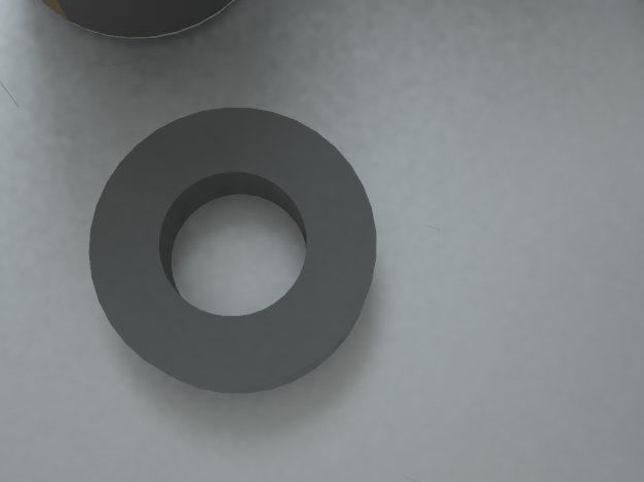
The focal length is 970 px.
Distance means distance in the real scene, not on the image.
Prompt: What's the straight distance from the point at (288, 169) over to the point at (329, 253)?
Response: approximately 2.1 centimeters

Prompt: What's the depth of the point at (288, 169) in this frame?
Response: approximately 21.4 centimeters

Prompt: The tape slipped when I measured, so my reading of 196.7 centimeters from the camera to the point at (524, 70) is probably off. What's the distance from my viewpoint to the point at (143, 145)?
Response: approximately 21.4 centimeters

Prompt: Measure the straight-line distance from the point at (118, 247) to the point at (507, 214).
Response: approximately 9.1 centimeters

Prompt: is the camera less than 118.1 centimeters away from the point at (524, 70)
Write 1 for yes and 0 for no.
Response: 1

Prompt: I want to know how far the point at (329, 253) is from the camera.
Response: approximately 21 centimeters

